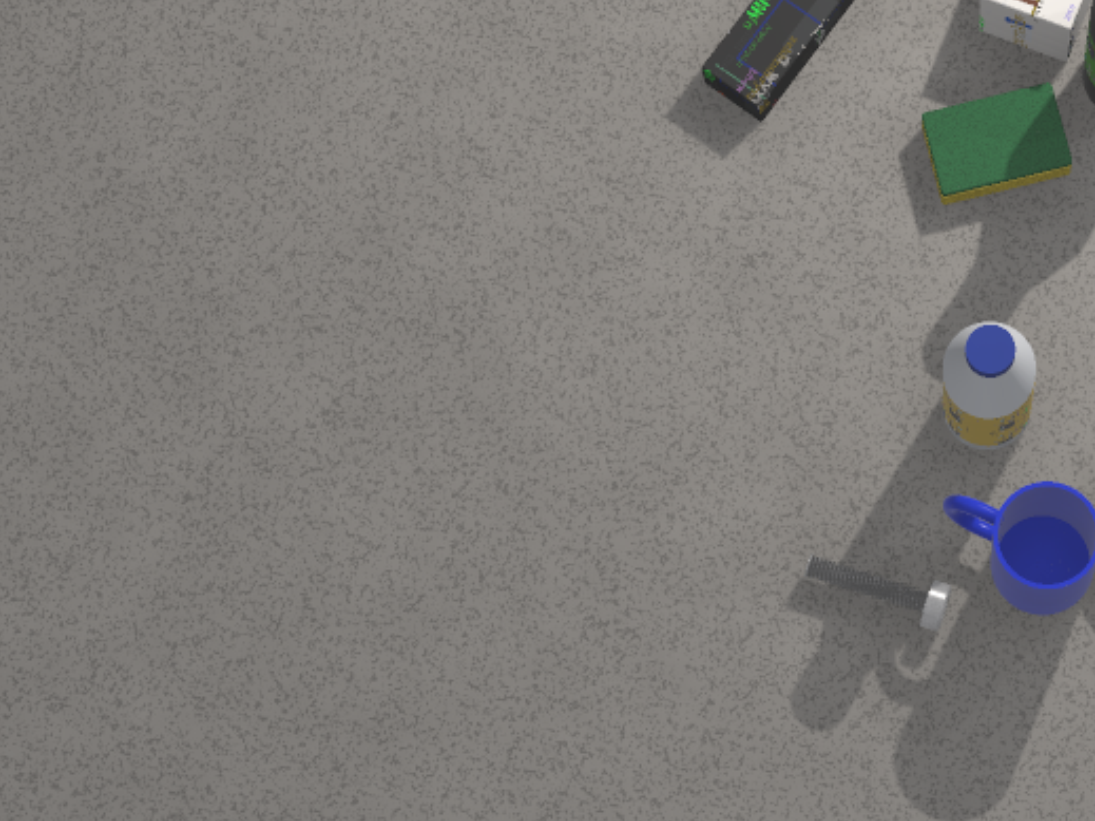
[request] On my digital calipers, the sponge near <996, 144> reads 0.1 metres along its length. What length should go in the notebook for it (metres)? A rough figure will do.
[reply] 0.1 metres
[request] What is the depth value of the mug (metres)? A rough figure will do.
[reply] 2.7 metres
